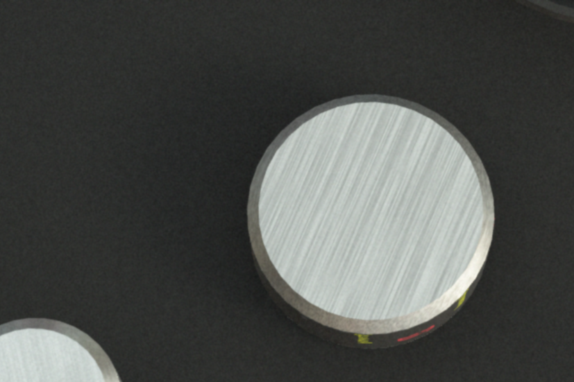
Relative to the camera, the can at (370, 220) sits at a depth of 838mm.
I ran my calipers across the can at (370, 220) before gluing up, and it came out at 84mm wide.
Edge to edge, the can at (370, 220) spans 84mm.
